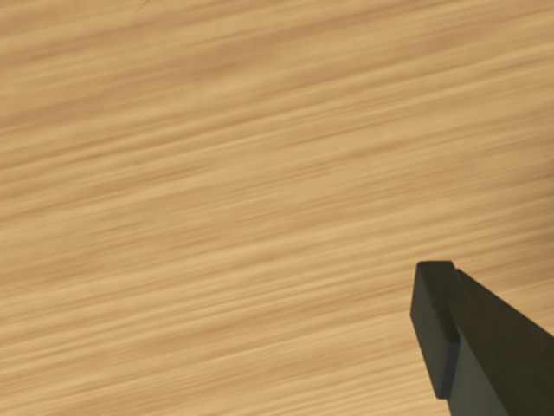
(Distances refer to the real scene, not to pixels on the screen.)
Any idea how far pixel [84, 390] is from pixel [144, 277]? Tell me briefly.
The 3D distance between pixel [84, 390] and pixel [144, 277] comes to 70 mm.

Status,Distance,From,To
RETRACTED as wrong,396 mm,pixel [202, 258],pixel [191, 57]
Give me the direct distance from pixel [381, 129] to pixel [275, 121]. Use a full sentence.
A straight line from pixel [381, 129] to pixel [275, 121] would be 31 mm long.

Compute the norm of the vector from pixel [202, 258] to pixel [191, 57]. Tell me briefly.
Pixel [202, 258] and pixel [191, 57] are 76 mm apart.

